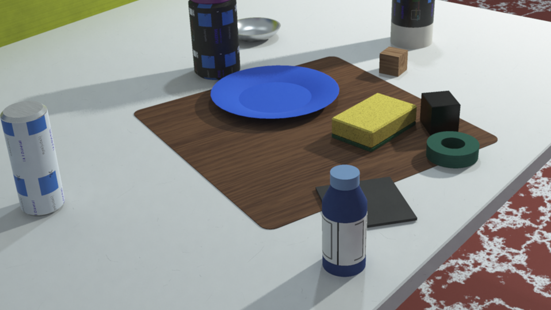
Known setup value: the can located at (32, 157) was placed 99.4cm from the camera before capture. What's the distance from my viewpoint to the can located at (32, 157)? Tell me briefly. The camera is 99.4cm from the can located at (32, 157).
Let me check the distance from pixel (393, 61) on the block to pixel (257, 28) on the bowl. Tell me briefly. I get 35.7cm.
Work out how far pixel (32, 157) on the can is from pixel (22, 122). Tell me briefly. It comes to 5.1cm.
